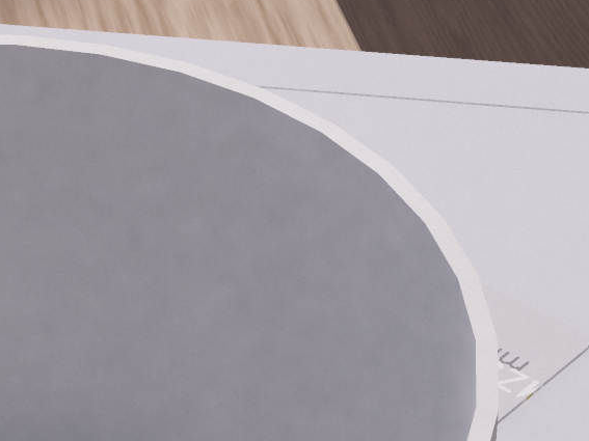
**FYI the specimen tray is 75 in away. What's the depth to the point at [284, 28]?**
49.5 in.

